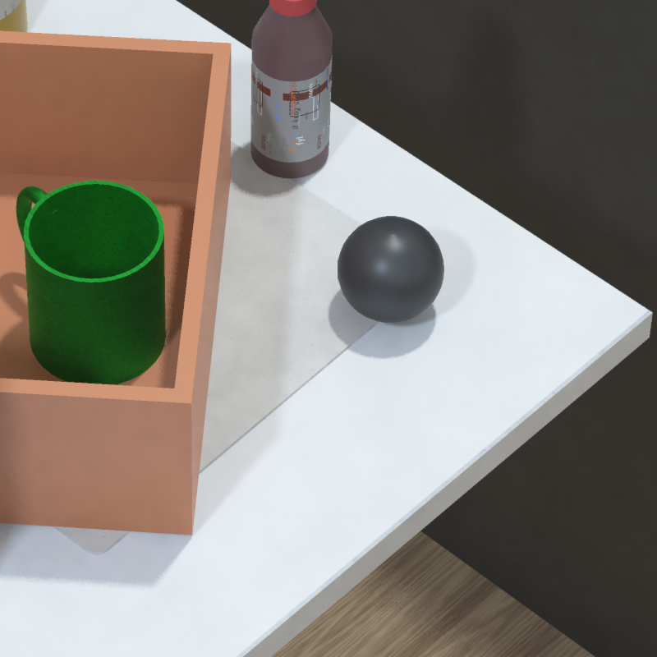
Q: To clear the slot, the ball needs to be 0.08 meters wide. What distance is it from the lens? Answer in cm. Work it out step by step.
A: Actual size: about 6.5 cm
Endpoints: (337, 269), (443, 269)
Size in pixels = 443 - 337 = 106 px
Focal length: about 3640 px
Distance = focal length * actual size / size in pixels = 3640 * 6.5 / 106 = 223.2 cm
